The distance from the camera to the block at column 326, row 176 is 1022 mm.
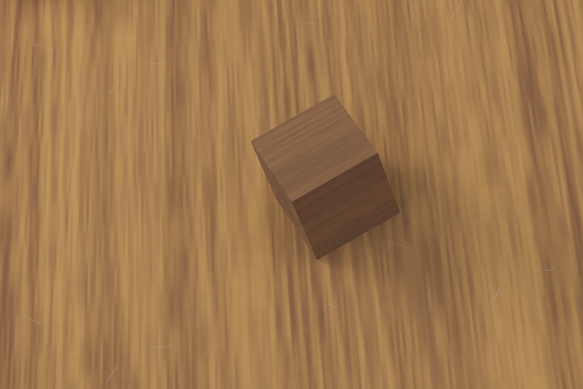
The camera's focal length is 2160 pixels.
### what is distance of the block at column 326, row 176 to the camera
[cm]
102.2 cm

